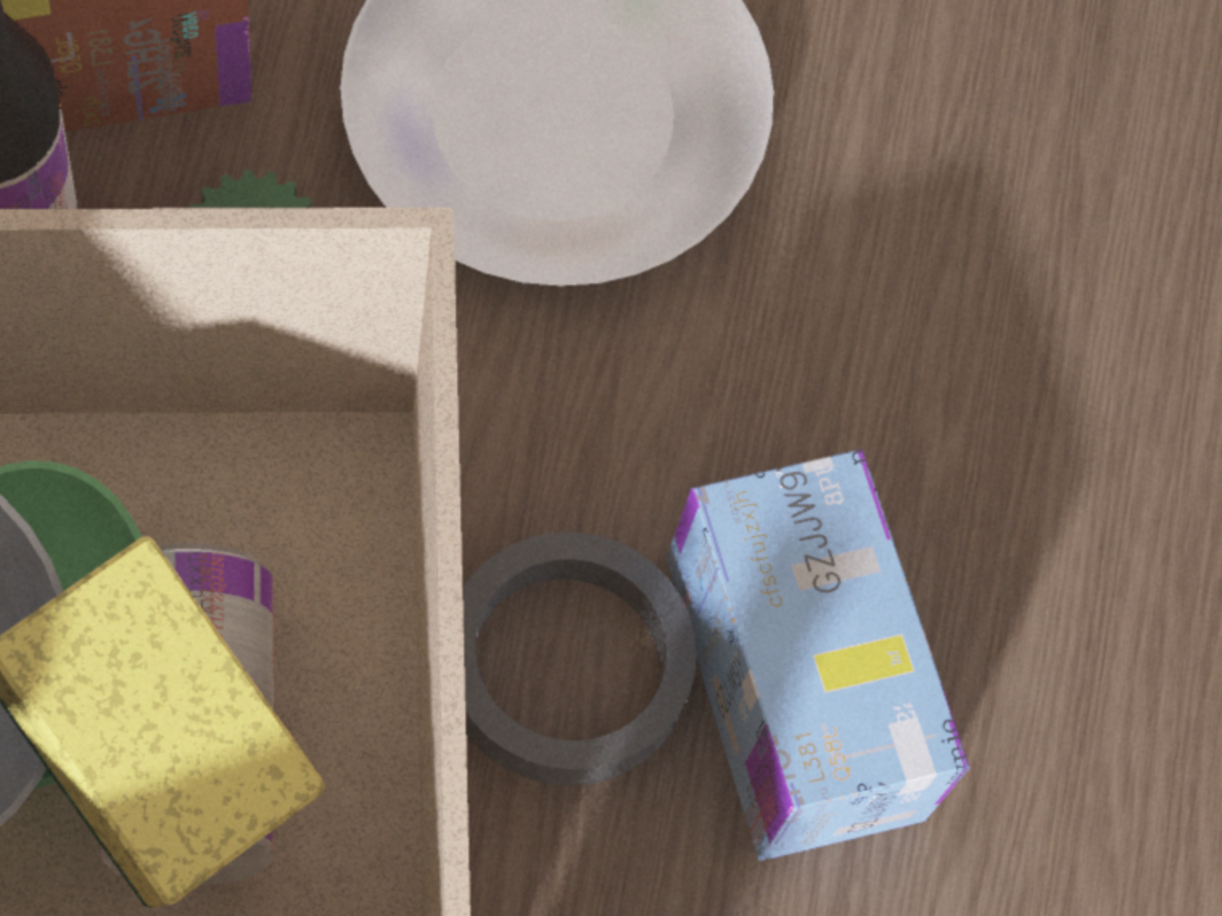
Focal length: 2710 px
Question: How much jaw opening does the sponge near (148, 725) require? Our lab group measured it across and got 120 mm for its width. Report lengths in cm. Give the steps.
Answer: Physical size ≈ 12.0 cm (given)
No estimate is needed, so the answer is 12.0 cm.
